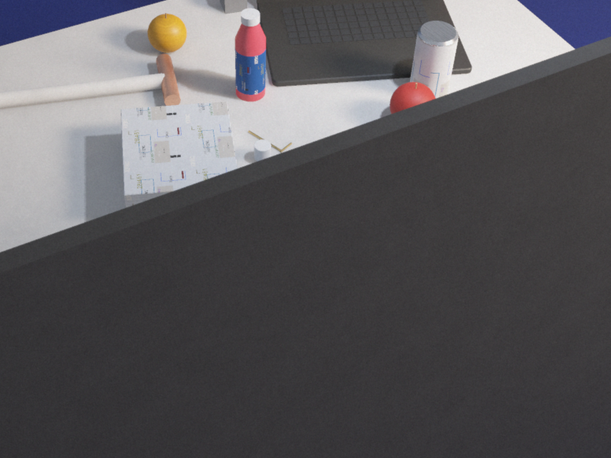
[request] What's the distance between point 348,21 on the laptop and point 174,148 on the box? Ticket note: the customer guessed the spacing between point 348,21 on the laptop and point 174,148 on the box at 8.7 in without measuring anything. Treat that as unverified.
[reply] 19.2 in.
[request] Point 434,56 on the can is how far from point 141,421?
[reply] 33.3 in.
